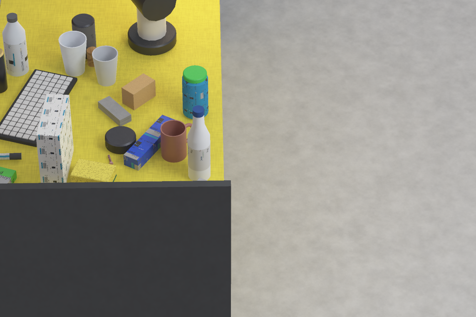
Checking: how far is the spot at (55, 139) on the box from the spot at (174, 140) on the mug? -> 34 cm
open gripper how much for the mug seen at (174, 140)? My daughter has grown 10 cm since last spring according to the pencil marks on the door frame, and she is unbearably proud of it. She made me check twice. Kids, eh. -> 7 cm
